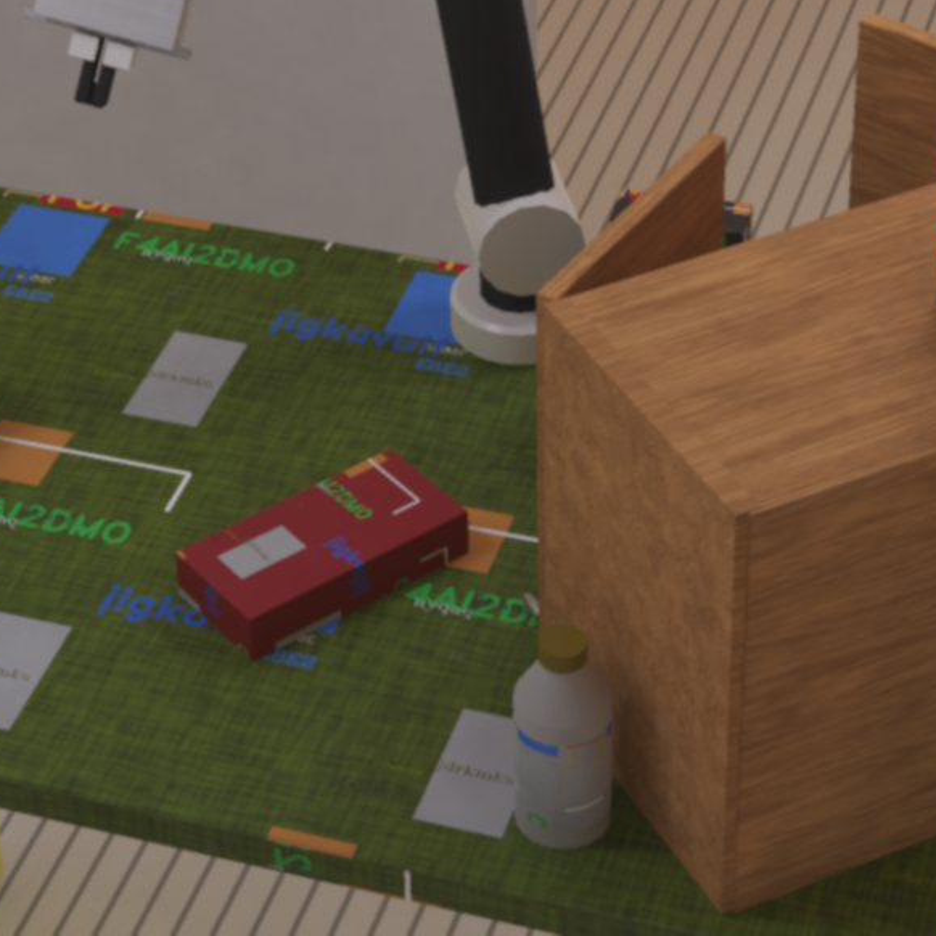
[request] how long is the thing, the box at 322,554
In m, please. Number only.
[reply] 0.19
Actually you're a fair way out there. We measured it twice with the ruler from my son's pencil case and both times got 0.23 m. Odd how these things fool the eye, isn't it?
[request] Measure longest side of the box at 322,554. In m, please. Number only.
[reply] 0.23
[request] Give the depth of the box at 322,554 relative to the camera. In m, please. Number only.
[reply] 2.73
